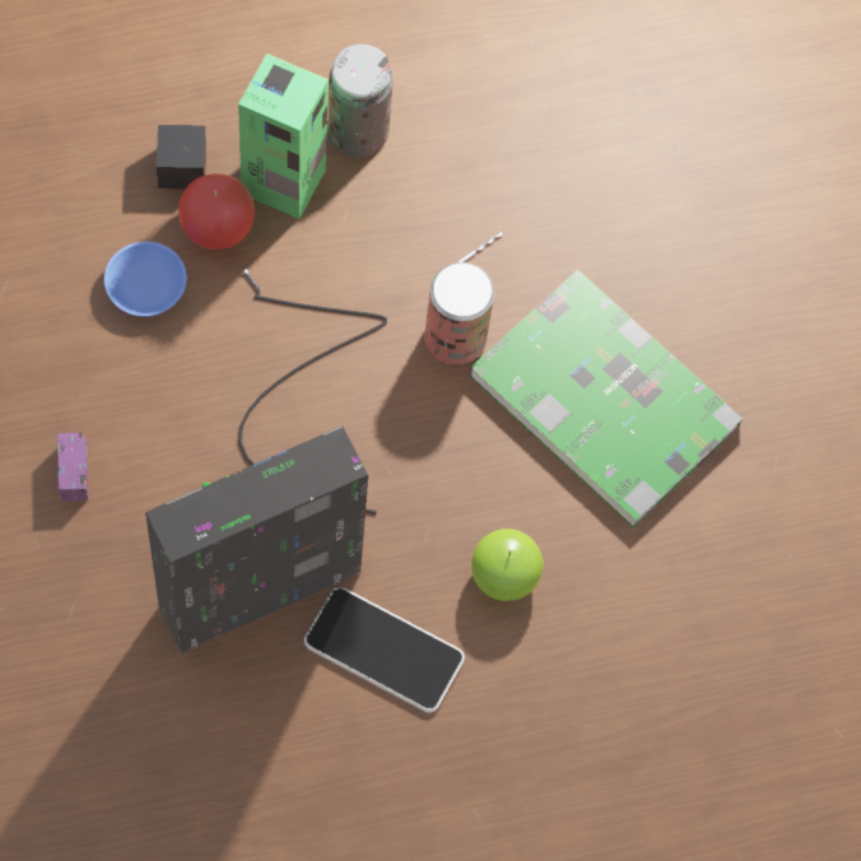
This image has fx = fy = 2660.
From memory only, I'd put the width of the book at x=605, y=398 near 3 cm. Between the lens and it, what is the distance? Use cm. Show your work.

Real span ≈ 16.7 cm
Endpoints: (553, 452), (656, 341)
Span in the image = √((656 − 553)² + (452 − 341)²) = 151 px
Depth = focal length × real span ÷ span in the image = 2660 × 16.7 ÷ 151 = 294.2 cm
